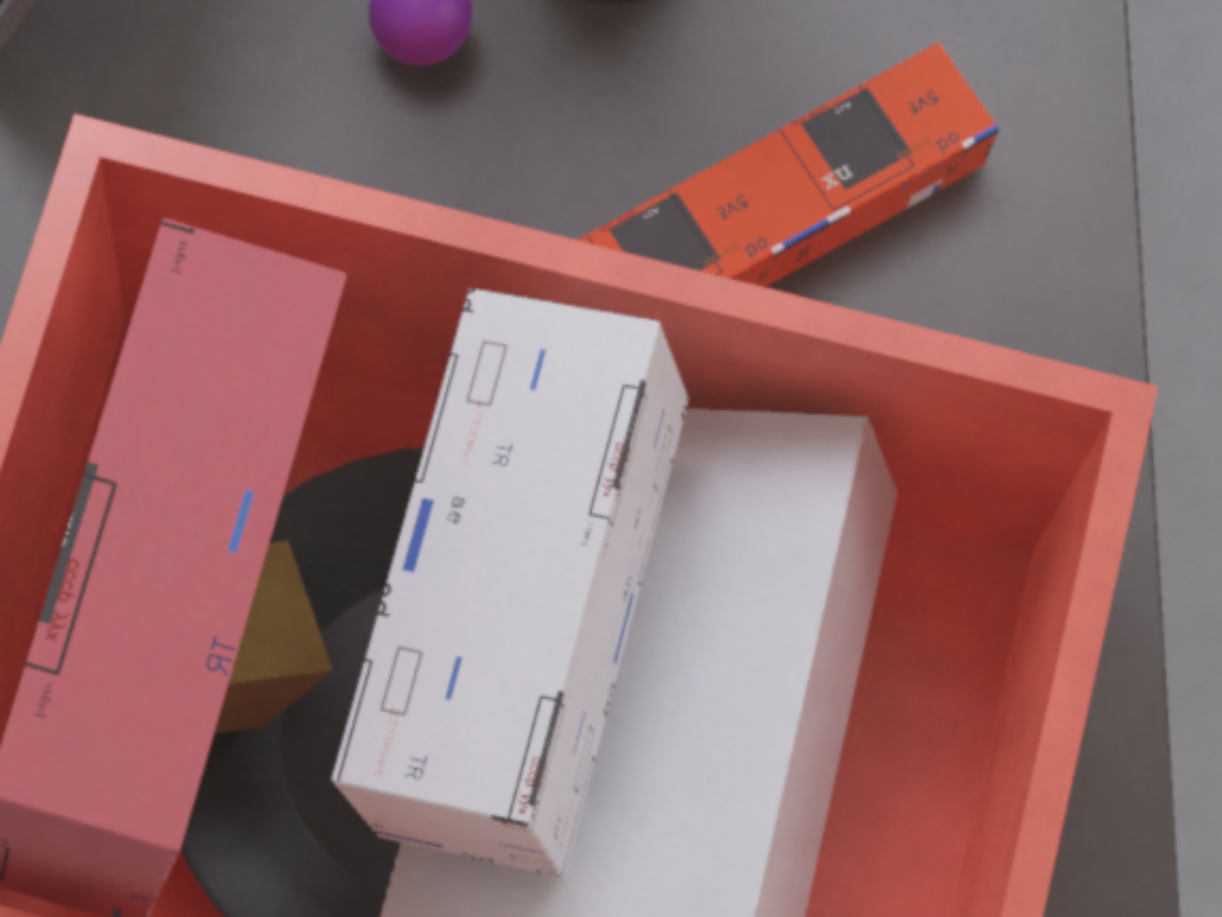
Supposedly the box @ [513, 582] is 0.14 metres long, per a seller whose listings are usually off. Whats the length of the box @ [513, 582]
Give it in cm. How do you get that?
Depth ≈ 131.9 cm
Endpoints: (442, 849), (583, 309)
Apparent size = √((583 − 442)² + (849 − 309)²) = 558 px
Focal length ≈ 3800 px
Physical size = depth × apparent size ÷ focal length = 131.9 × 558 ÷ 3800 = 19.4 cm
